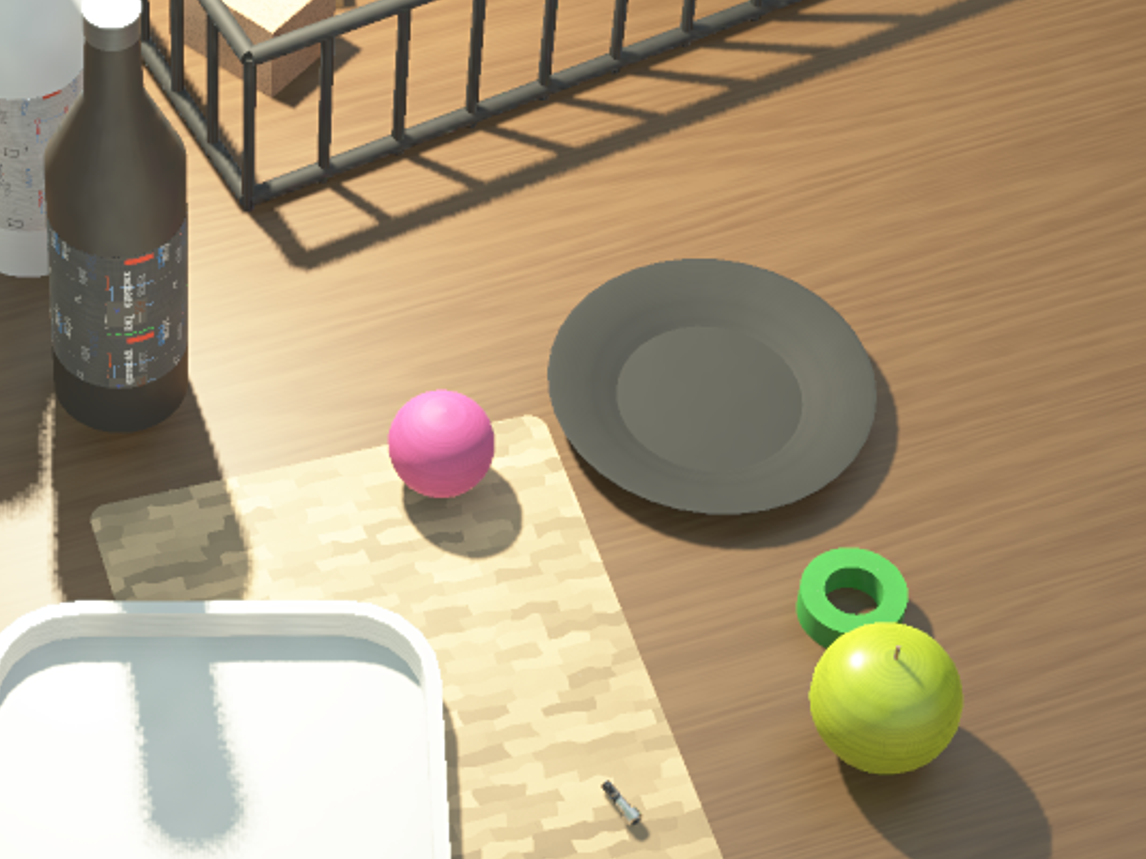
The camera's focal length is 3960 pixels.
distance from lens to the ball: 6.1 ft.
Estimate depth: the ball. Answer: 6.1 ft.
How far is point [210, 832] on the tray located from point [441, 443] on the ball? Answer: Approximately 0.7 ft.
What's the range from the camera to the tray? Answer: Approximately 5.8 ft.
